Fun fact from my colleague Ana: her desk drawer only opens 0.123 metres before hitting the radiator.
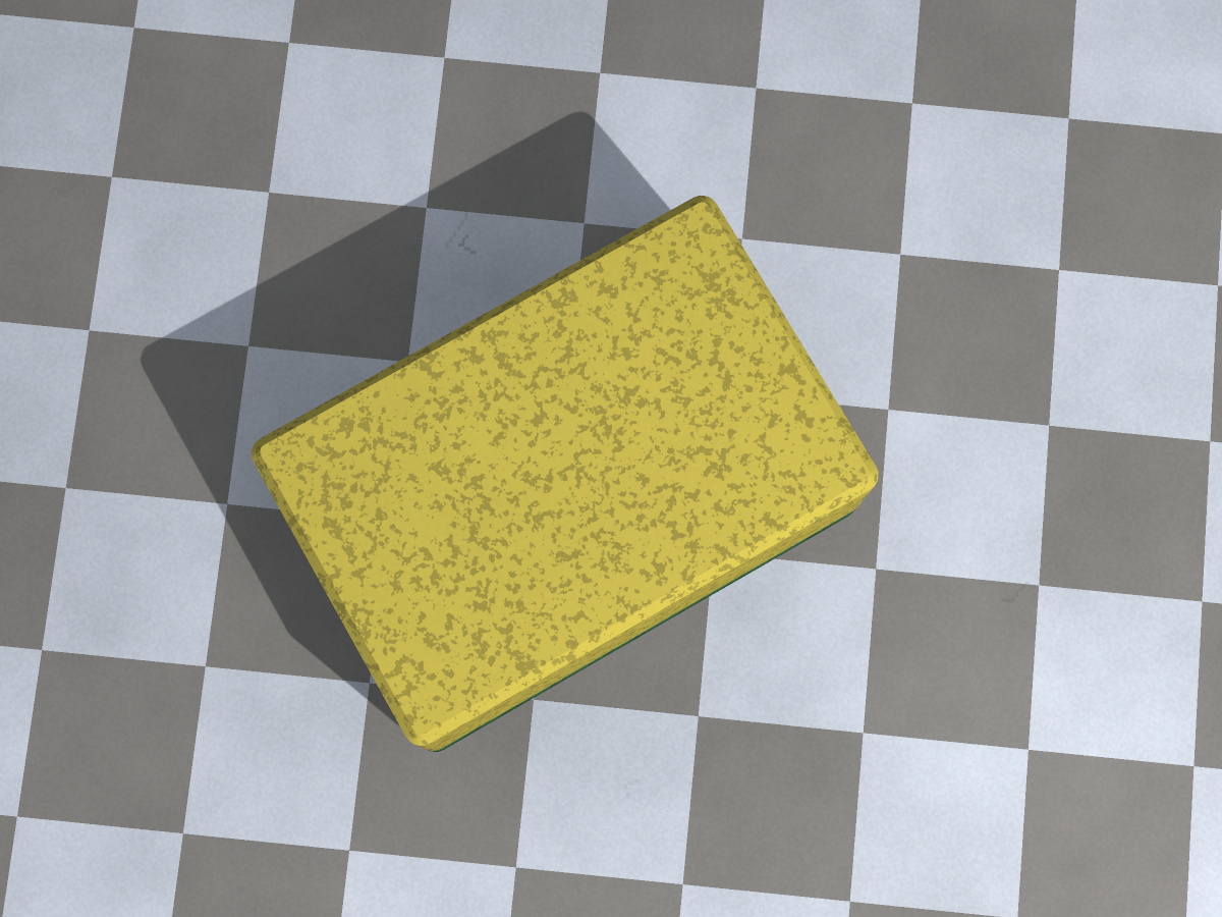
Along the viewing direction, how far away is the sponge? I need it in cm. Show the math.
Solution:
Real size: about 7.0 cm
Edge pixels: (478, 317), (655, 626)
Size in pixels = sqrt((655 - 478)^2 + (626 - 317)^2) = 356 px
Focal length: about 2060 px
Distance = focal length * real size / size in pixels = 2060 * 7.0 / 356 = 40.5 cm
